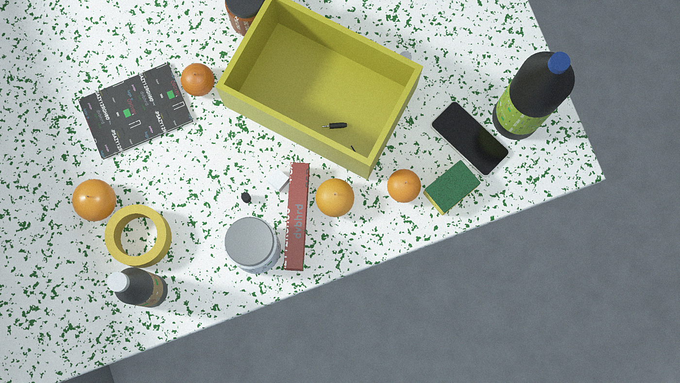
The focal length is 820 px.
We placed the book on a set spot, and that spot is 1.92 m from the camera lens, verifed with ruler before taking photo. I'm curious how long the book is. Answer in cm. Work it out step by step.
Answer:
Depth ~ 192.0 cm (given)
Edges: (90, 129), (180, 92)
Size in pixels = sqrt((180 - 90)**2 + (129 - 92)**2) = 97 px
Real size = depth * size in pixels / focal length = 192.0 * 97 / 820 = 22.7 cm
